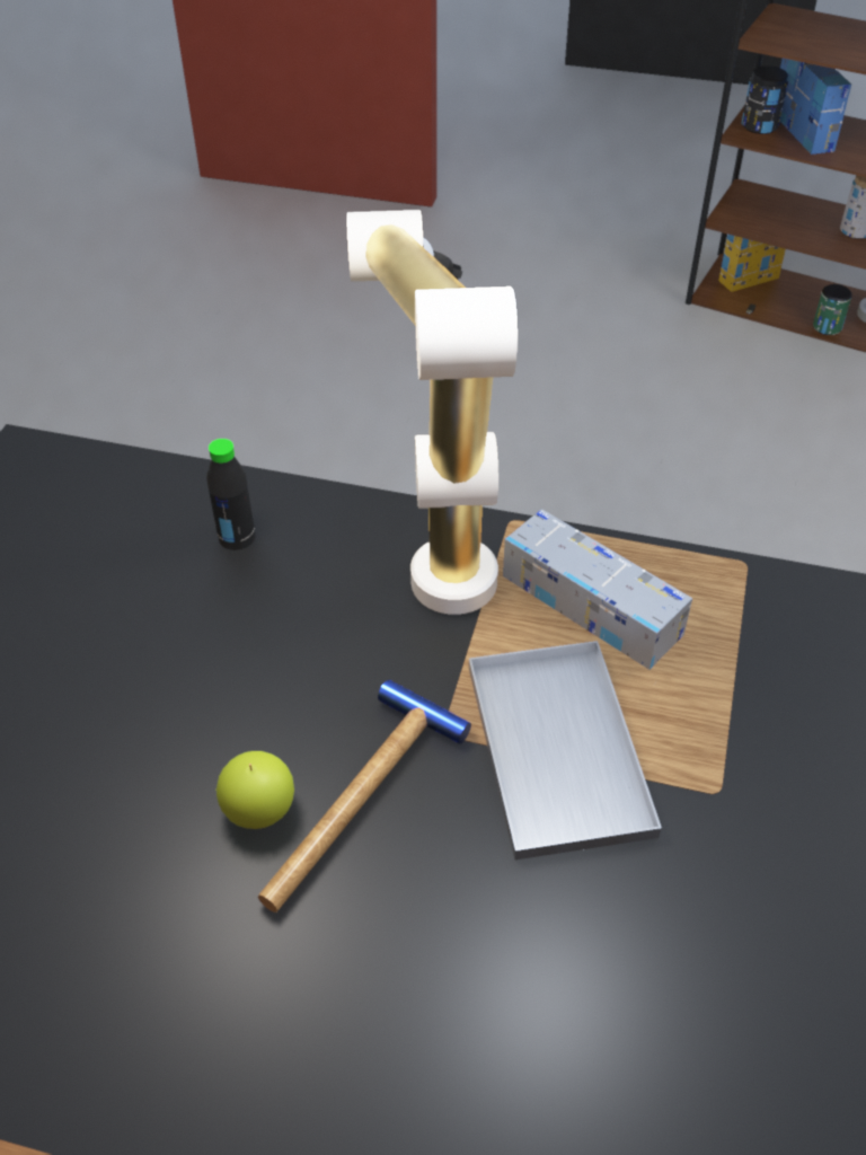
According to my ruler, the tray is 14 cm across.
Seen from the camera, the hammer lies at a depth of 109 cm.
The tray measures 14 cm across.
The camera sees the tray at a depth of 113 cm.
